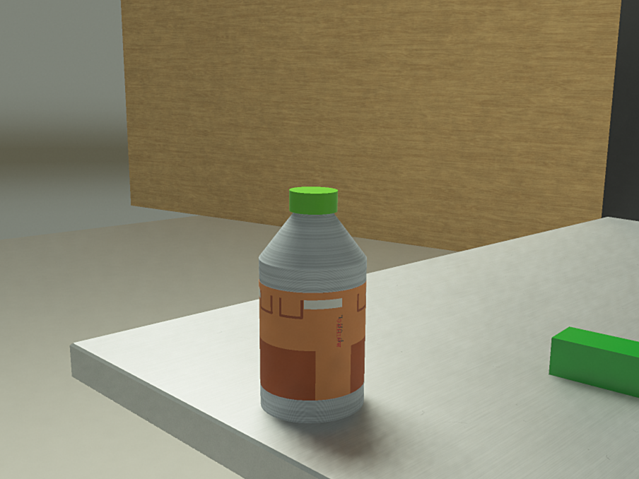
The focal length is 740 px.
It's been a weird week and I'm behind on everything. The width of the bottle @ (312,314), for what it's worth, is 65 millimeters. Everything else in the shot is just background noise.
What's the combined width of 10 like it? 650 millimeters.
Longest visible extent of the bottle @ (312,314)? About 145 millimeters.
